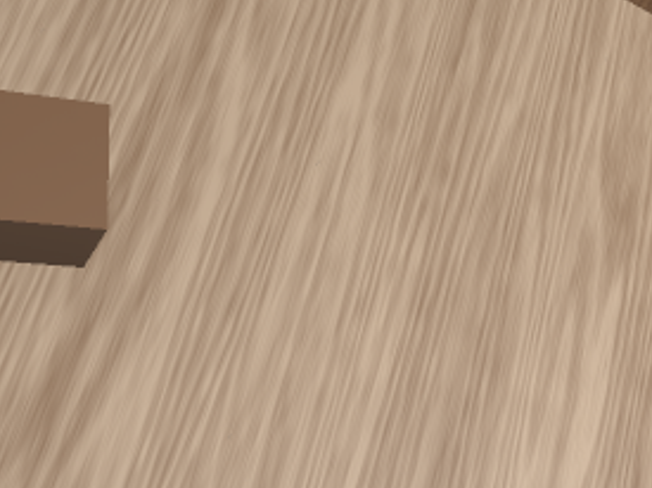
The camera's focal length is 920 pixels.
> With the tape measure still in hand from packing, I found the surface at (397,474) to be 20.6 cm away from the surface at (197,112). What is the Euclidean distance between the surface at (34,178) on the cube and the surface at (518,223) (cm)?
It comes to 27.8 cm.
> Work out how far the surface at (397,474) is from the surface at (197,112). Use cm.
20.6 cm, going by the figure you gave.
